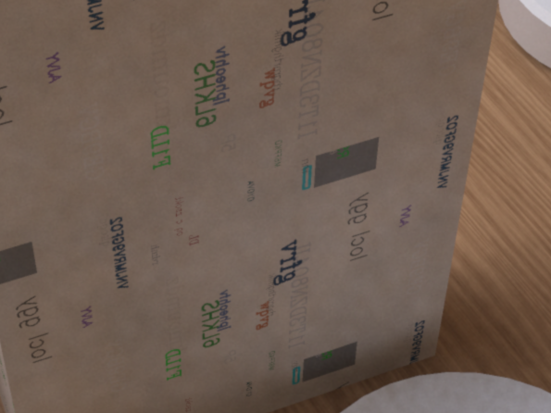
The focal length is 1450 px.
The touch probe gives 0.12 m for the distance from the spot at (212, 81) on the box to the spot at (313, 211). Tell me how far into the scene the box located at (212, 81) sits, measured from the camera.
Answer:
Approximately 0.605 m
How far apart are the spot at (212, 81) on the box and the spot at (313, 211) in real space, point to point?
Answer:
0.12 m
